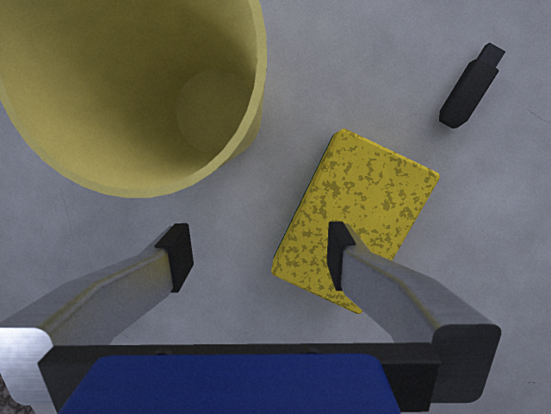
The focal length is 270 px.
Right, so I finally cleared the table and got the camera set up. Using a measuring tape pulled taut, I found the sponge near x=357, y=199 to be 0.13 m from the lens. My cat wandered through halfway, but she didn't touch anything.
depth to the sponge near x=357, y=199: 0.13 m
